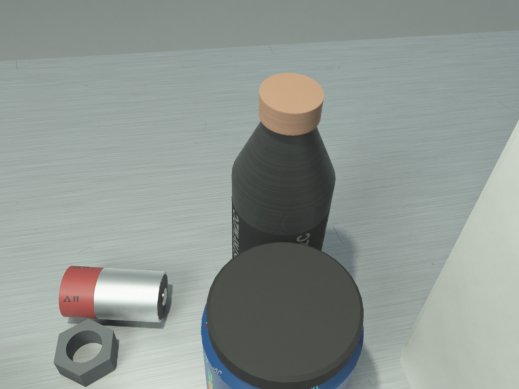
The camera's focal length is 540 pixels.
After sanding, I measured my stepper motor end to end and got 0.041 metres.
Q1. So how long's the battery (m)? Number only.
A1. 0.065

